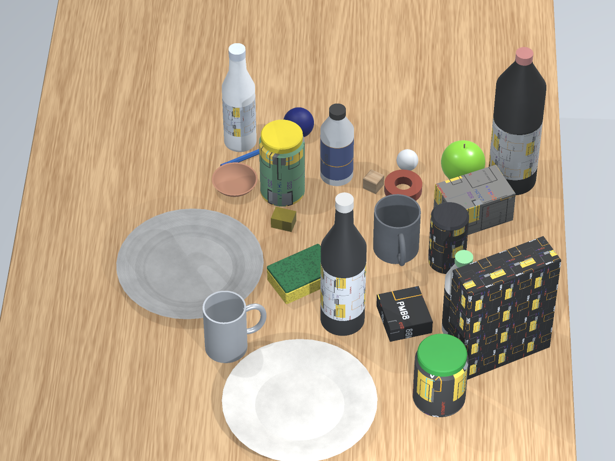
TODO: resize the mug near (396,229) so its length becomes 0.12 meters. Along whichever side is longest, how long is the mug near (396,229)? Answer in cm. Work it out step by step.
Distance from the camera ≈ 372.1 cm
Opposite edges: (395, 263), (398, 194)
Span in the image = sqrt((398 - 395)^2 + (263 - 194)^2) = 69 px
Focal length ≈ 2120 px
Physical span = distance from the camera * span in the image / focal length = 372.1 * 69 / 2120 = 12.1 cm
